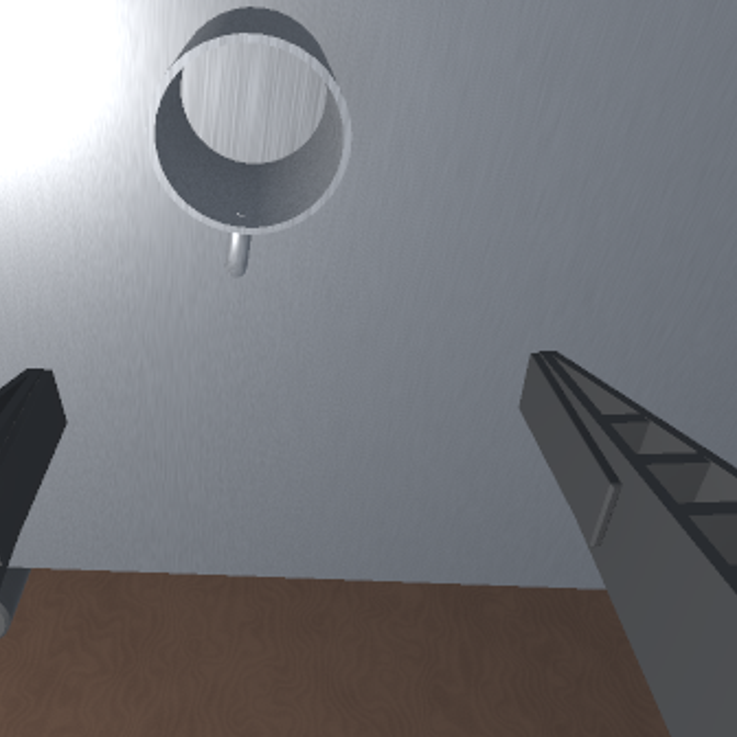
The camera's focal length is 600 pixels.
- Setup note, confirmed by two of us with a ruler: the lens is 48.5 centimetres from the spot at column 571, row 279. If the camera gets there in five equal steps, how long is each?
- 9.7 centimetres
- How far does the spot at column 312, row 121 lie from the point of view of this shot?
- Approximately 36.9 centimetres
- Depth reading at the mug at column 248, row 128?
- Approximately 36.5 centimetres
